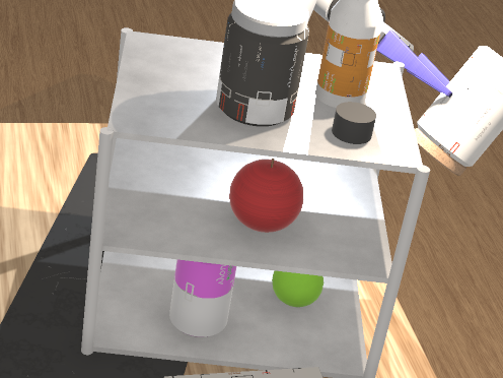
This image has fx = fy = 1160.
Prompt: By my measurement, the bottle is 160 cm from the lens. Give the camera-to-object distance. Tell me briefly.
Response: 160 cm from the camera.

